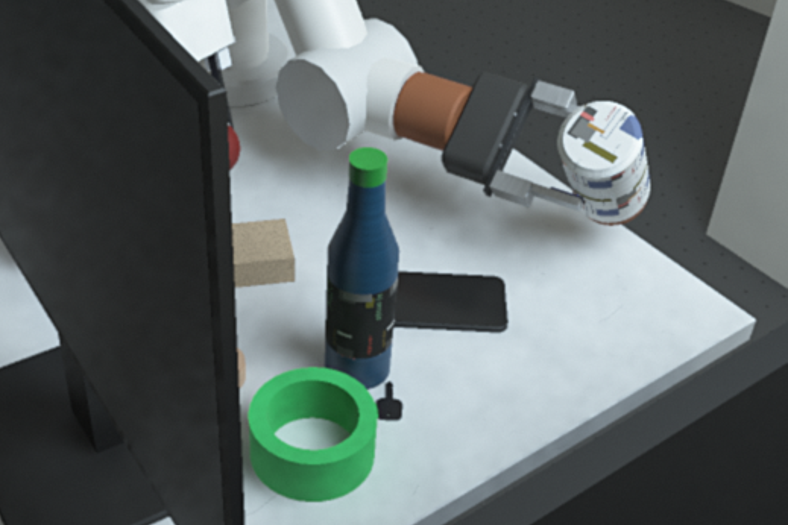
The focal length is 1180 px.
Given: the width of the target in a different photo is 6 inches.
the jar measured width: 3 inches.
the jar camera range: 41 inches.
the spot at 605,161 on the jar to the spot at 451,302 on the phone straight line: 8 inches.
